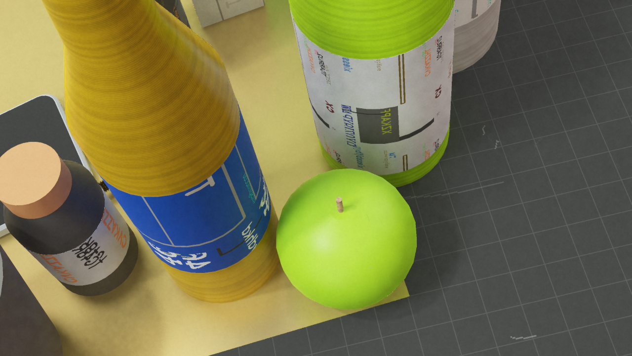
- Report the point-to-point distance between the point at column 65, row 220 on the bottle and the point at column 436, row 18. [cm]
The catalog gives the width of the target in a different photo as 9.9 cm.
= 17.7
